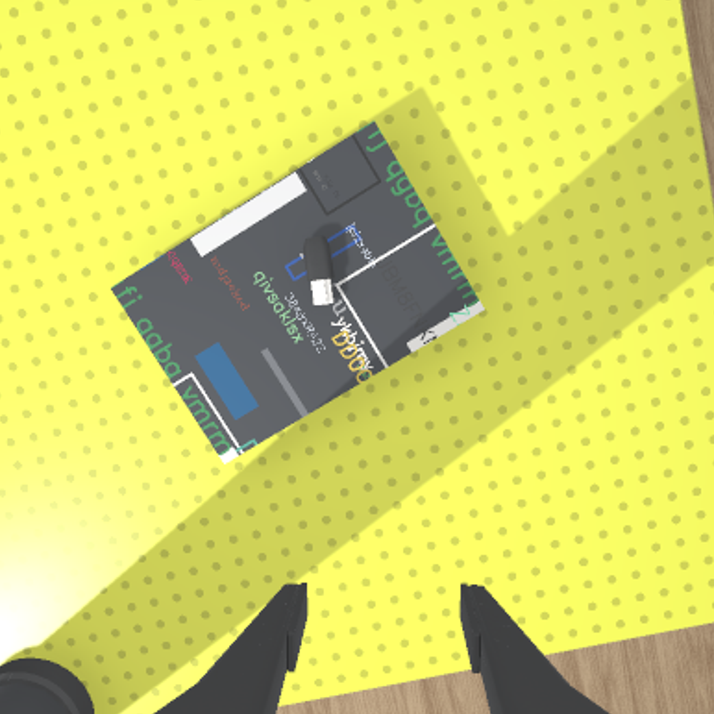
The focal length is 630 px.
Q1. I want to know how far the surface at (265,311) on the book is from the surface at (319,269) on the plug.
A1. 4.6 cm.

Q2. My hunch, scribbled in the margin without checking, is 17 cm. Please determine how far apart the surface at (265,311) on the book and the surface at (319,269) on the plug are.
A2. 4.6 cm.

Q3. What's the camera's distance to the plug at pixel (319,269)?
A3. 38 cm.

